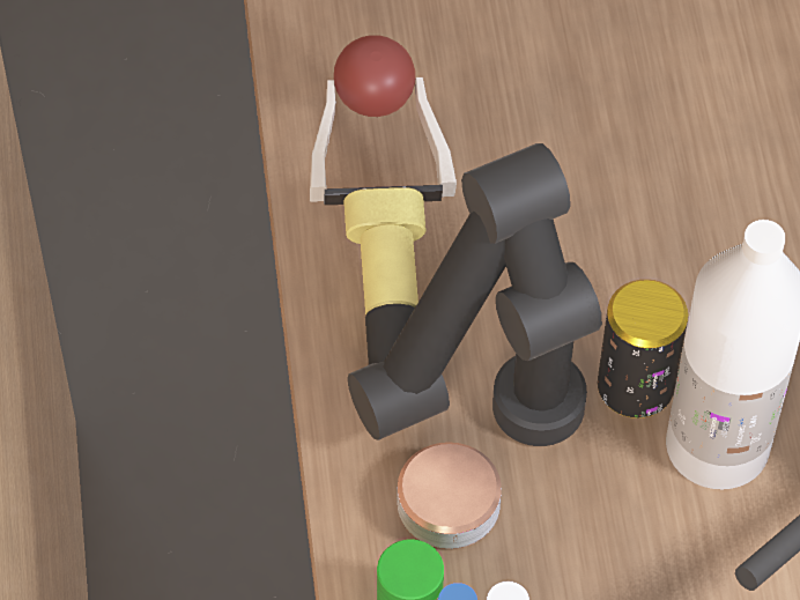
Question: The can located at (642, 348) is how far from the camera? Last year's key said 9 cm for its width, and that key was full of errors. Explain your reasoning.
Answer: Real size ≈ 6.4 cm
Endpoints: (602, 343), (680, 354)
Size in pixels = √((680 - 602)² + (354 - 343)²) = 79 px
Focal length ≈ 2590 px
Distance = focal length × real size / size in pixels = 2590 × 6.4 / 79 = 209.8 cm
